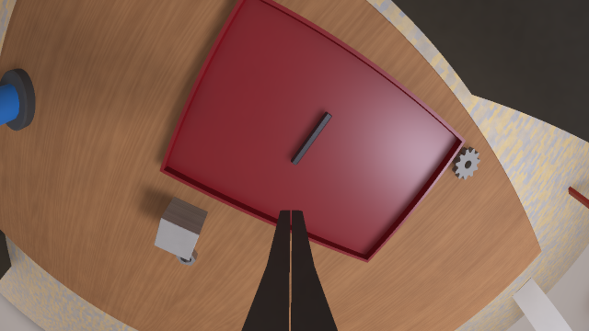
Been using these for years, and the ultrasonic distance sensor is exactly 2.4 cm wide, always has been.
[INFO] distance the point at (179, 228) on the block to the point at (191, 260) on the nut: 9.1 cm
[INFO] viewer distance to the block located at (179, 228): 25.7 cm
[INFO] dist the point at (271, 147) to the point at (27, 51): 37.6 cm
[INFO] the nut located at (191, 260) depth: 32.1 cm
